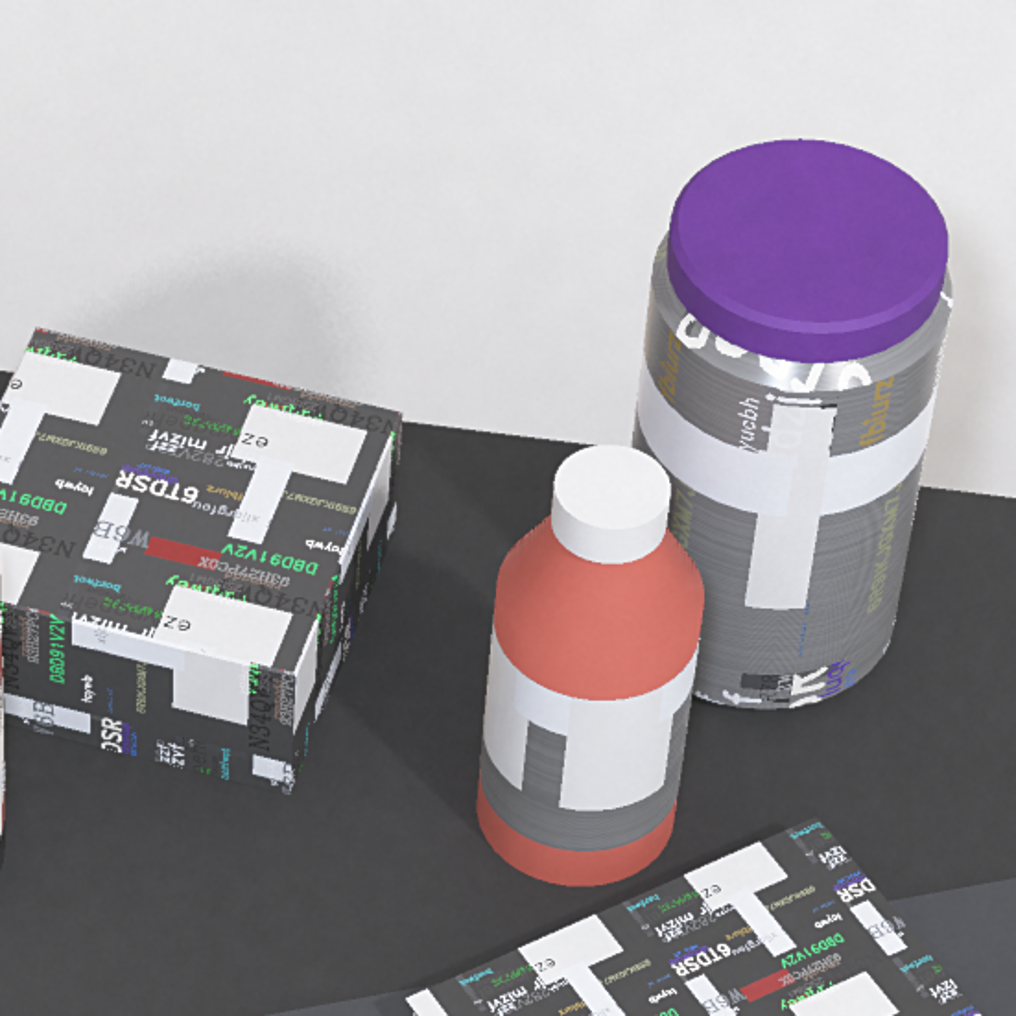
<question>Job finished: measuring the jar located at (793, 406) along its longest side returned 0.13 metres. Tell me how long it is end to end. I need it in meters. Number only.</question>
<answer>0.13</answer>
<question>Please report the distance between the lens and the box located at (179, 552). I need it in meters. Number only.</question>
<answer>1.15</answer>
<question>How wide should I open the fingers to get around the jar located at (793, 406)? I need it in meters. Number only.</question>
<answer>0.06</answer>
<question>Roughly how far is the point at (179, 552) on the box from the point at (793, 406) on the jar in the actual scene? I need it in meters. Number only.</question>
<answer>0.14</answer>
